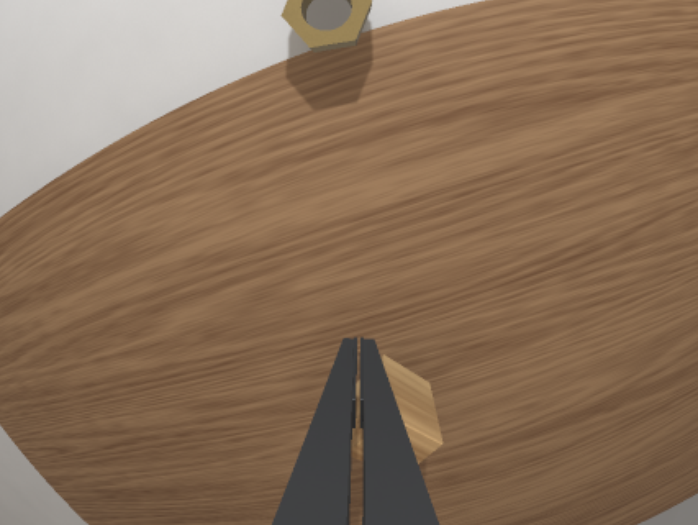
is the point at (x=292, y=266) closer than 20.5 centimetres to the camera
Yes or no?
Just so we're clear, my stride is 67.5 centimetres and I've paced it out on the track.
Yes

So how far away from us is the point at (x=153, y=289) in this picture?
17.1 centimetres

